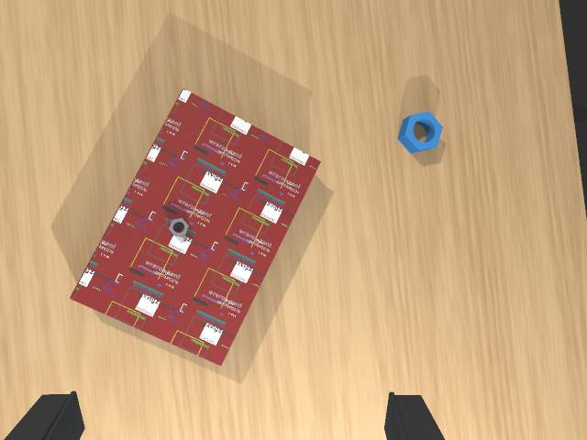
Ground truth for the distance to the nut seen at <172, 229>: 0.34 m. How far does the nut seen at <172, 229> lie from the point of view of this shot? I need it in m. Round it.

0.34 m.

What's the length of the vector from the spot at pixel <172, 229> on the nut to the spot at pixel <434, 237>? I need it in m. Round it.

About 0.23 m.

